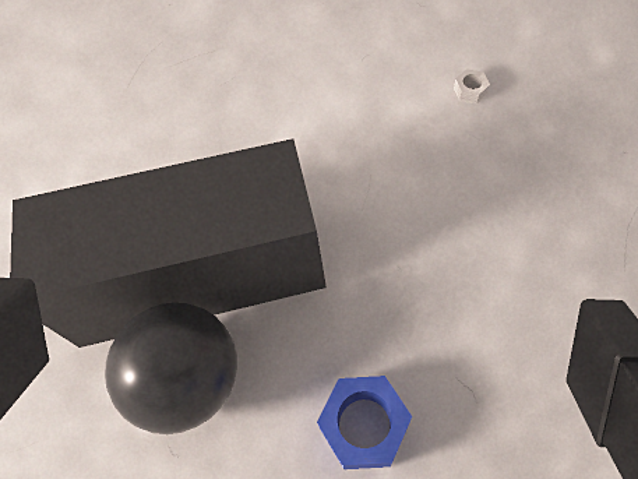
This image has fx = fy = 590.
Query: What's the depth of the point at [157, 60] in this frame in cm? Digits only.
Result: 27.5
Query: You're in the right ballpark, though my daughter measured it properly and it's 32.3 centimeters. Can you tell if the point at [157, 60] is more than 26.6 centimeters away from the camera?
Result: Yes.
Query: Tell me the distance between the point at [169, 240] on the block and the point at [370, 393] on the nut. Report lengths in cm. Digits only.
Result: 9.3
